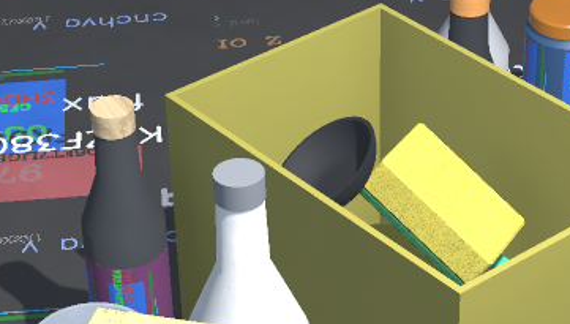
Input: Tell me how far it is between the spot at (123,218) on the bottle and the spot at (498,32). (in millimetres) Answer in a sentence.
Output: My estimate is 384 millimeters.
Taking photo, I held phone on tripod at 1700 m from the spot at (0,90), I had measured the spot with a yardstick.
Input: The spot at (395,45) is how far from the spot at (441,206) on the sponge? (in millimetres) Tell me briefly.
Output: Roughly 171 millimeters in a straight line.
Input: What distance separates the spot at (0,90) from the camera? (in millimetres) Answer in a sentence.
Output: 1700 m can't be right. It looks like about 1692 millimeters.
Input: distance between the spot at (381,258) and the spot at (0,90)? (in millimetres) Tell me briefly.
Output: approx 685 millimeters
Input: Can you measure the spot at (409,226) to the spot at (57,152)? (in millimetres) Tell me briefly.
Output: approx 468 millimeters
